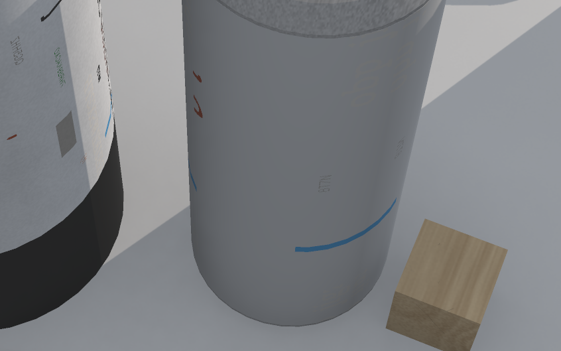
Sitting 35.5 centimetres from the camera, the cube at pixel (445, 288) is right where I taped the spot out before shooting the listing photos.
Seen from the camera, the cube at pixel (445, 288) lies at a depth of 35.5 centimetres.
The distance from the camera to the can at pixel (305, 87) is 26.9 centimetres.
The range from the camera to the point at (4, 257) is 33.8 centimetres.
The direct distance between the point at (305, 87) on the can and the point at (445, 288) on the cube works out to 10.5 centimetres.
